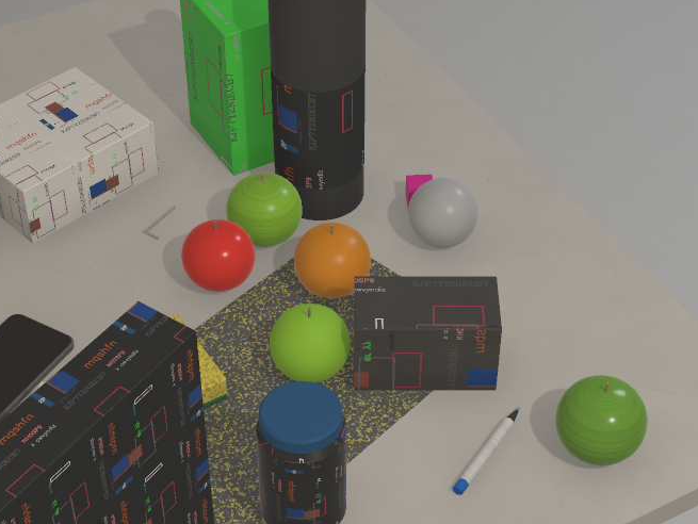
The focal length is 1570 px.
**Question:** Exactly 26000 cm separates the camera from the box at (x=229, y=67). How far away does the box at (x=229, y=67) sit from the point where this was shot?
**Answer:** That 26000 cm doesn't fit this picture. I'd estimate 149.4 cm.

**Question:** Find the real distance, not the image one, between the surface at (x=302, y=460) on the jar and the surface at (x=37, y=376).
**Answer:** 30.8 cm

